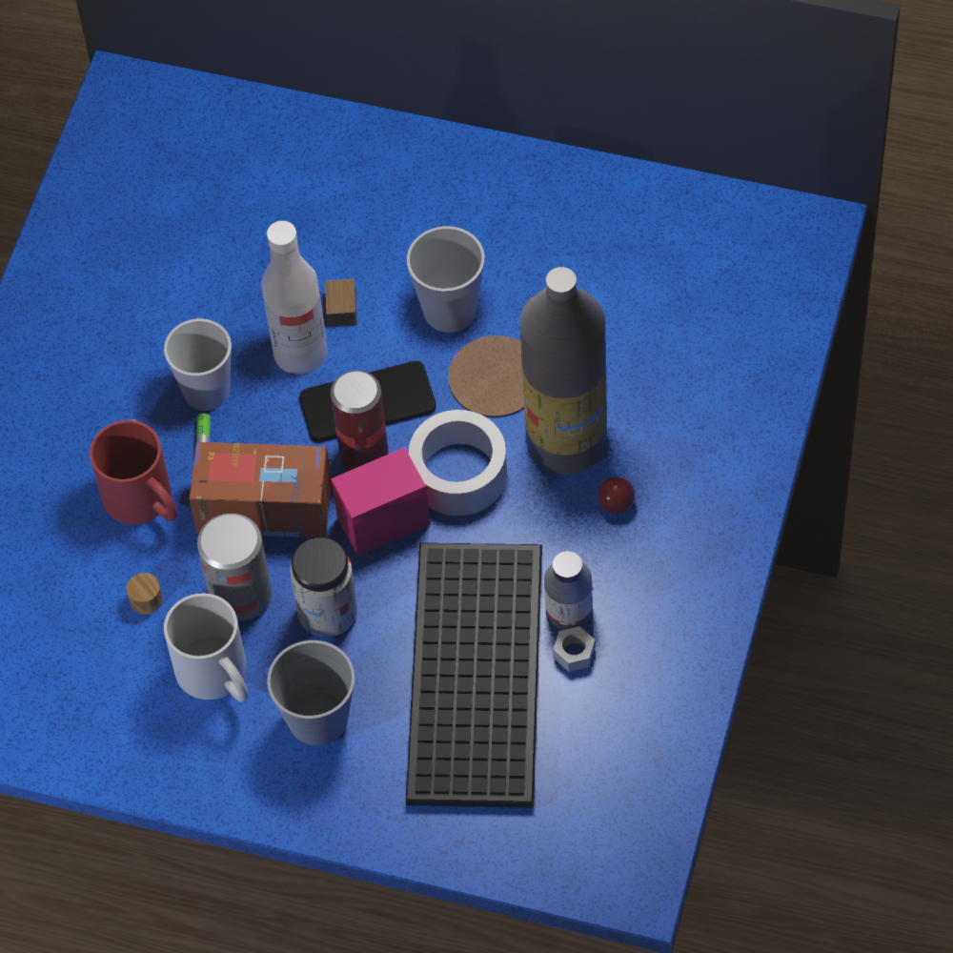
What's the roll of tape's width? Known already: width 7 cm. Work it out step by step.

Physical size = 7.0 cm (your figure)
So the width is 7.0 cm.
